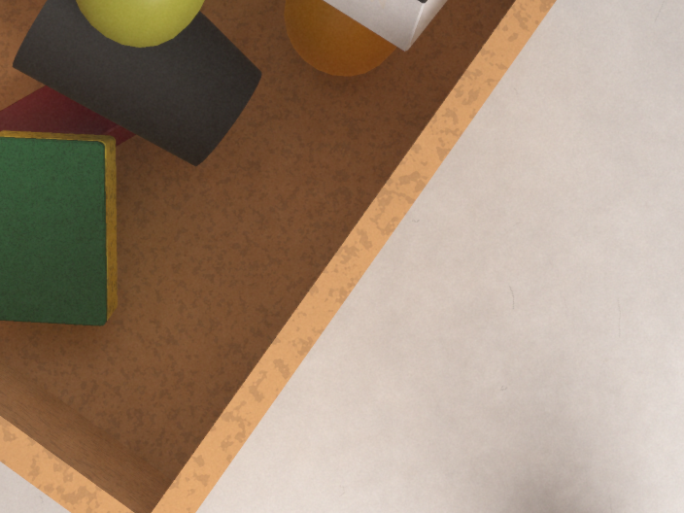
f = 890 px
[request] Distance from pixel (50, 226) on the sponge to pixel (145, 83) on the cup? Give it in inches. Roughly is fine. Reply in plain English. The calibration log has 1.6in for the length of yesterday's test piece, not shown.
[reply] Pixel (145, 83) on the cup and pixel (50, 226) on the sponge are 4in apart.
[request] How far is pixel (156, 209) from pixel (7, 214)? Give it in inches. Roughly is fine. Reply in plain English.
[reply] In the real scene, pixel (156, 209) and pixel (7, 214) are separated by 4in, point to point.
